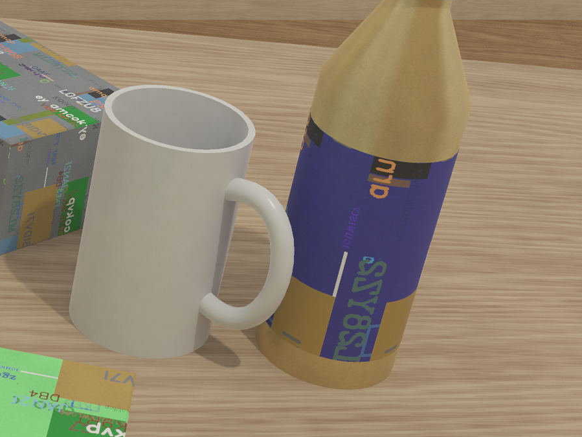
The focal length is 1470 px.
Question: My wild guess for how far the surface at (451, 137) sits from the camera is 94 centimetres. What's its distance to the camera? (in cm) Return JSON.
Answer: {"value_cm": 61.3}

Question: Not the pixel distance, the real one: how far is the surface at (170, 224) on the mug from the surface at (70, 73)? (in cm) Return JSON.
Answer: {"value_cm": 16.6}

